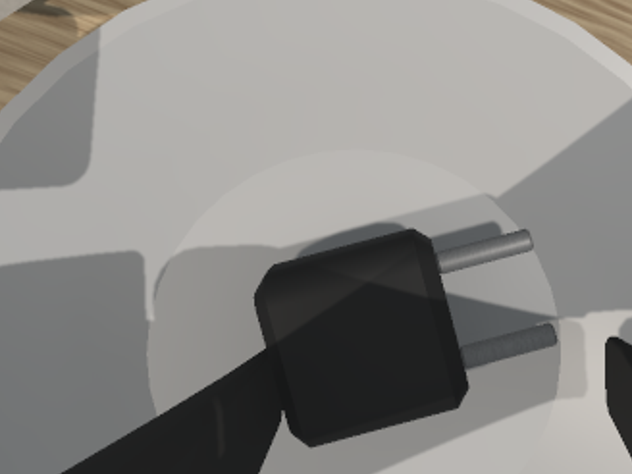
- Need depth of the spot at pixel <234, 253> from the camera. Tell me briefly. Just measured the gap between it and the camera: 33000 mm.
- 33000 mm can't be right. It looks like about 136 mm.
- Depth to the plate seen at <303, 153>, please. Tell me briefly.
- That's 130 mm.
